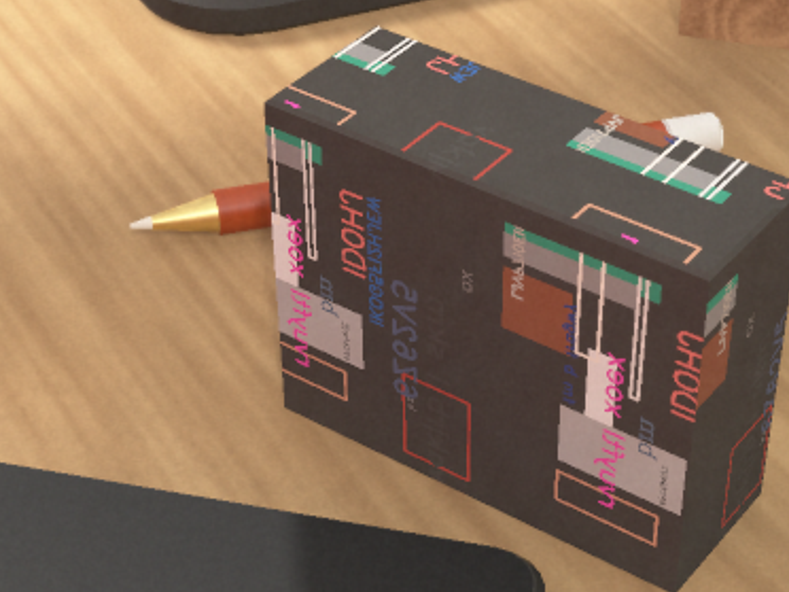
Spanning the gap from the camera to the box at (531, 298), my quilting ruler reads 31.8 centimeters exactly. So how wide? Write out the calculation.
Distance ≈ 31.8 cm (from the question)
Endpoints: (271, 216), (773, 401)
Apparent size = √((773 - 271)² + (401 - 216)²) = 535 px
Focal length ≈ 1950 px
Actual size = distance × apparent size / focal length = 31.8 × 535 / 1950 = 8.7 cm
